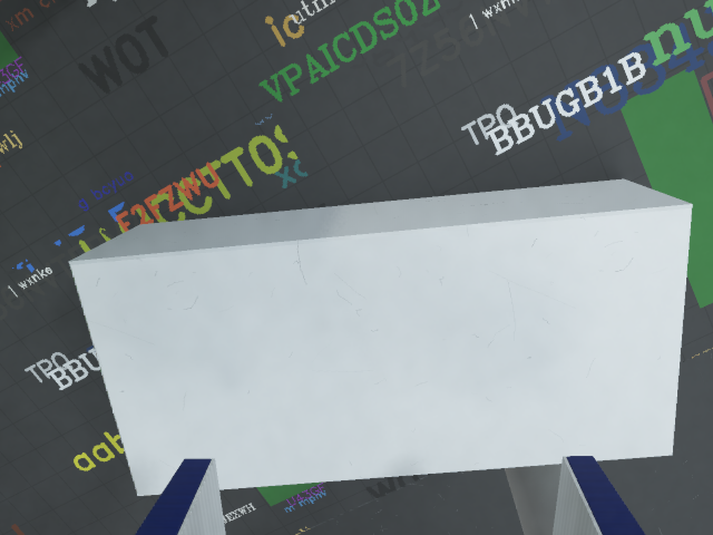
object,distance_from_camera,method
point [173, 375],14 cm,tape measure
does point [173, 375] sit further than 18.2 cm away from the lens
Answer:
No.
